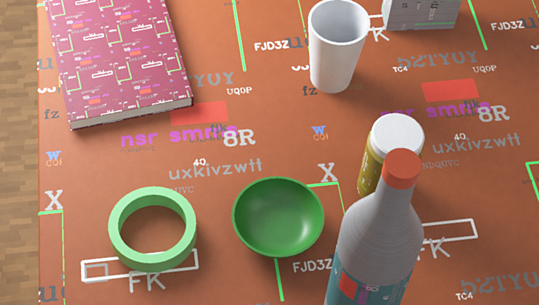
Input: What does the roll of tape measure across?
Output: approximately 9.6 cm
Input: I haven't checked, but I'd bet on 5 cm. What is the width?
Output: approximately 9.6 cm
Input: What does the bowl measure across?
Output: approximately 10.3 cm
